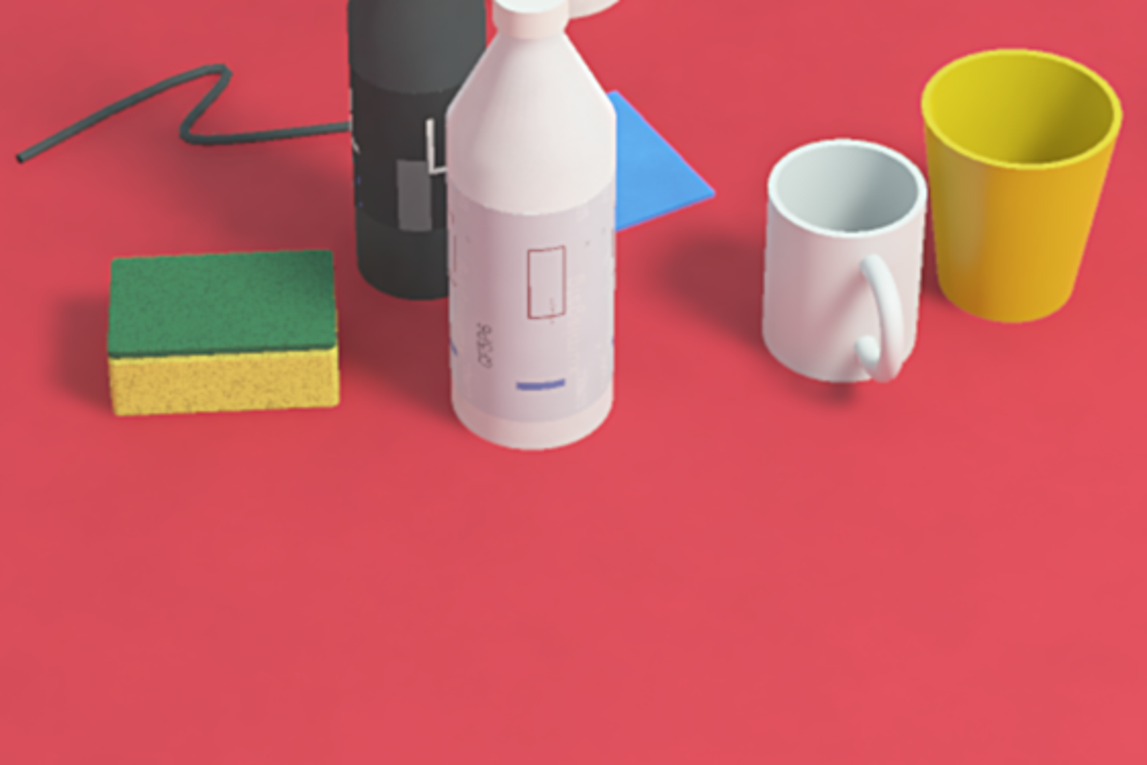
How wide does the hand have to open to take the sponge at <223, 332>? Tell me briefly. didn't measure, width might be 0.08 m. It measures about 0.1 m.
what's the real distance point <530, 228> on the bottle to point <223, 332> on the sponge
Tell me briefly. About 0.16 m apart.
